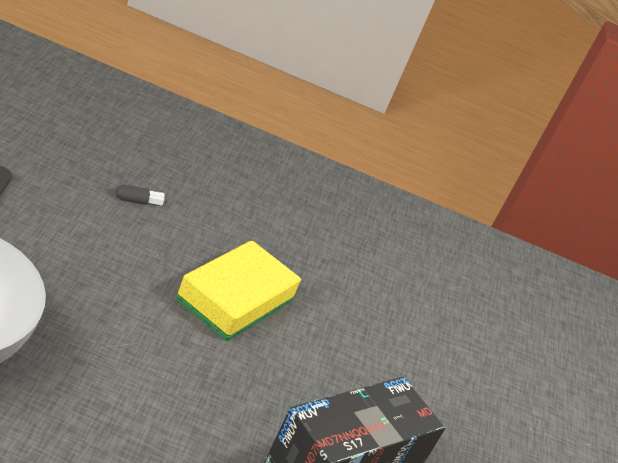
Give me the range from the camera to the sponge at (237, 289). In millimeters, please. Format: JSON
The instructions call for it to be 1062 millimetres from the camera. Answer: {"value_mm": 940}
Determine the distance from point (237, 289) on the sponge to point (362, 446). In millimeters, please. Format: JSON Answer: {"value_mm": 214}
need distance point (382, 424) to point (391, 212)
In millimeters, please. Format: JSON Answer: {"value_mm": 409}
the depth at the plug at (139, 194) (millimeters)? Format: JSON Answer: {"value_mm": 1033}
